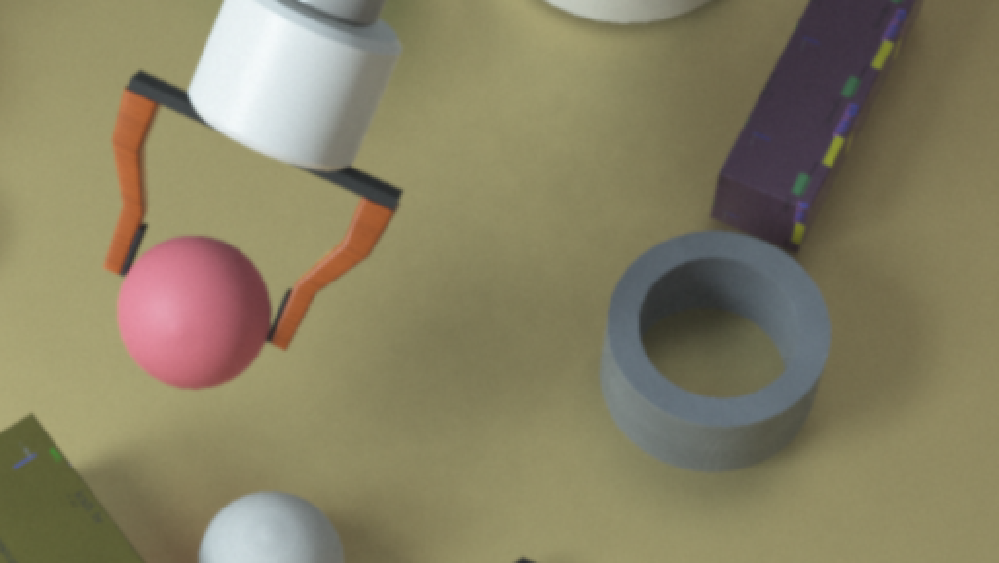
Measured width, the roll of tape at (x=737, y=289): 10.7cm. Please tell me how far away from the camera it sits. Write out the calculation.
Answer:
Physical span ~ 10.7 cm (your figure)
Endpoints: (606, 330), (820, 373)
Span in the image = sqrt((820 - 606)**2 + (373 - 330)**2) = 218 px
Focal length ~ 2820 px
Depth = focal length * physical span / span in the image = 2820 * 10.7 / 218 = 138.4 cm
